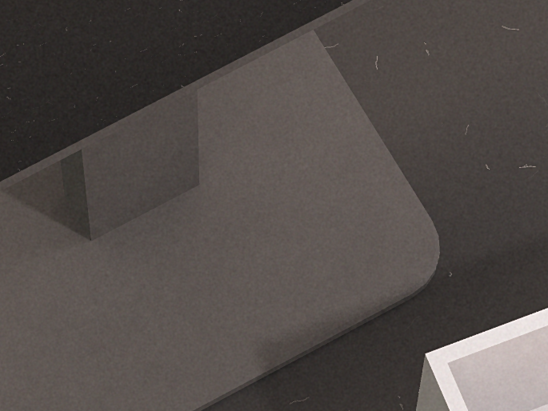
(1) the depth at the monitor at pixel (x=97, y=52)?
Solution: about 1.35 metres
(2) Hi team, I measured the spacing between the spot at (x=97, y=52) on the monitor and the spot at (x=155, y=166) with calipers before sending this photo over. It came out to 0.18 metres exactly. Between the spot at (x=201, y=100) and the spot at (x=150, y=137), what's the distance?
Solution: about 0.1 metres
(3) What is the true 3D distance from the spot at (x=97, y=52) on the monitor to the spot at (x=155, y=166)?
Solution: 0.18 metres
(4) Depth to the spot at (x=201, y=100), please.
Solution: about 1.61 metres
